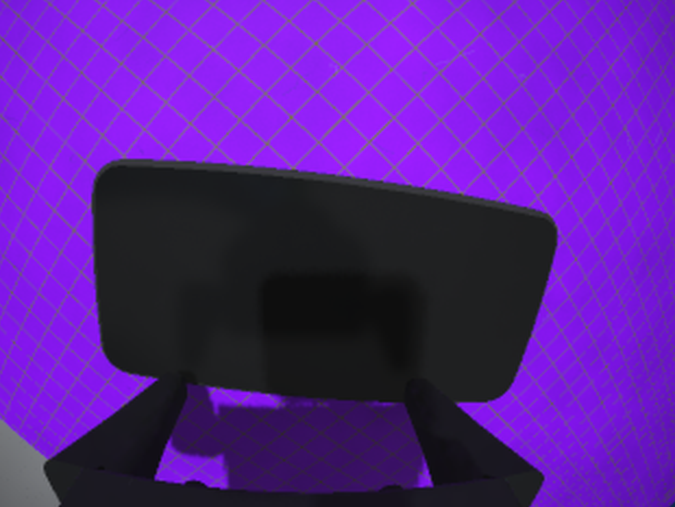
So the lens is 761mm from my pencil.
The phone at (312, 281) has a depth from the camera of 114mm.
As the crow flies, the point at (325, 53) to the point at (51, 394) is 176mm.
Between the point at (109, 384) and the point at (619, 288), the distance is 222mm.
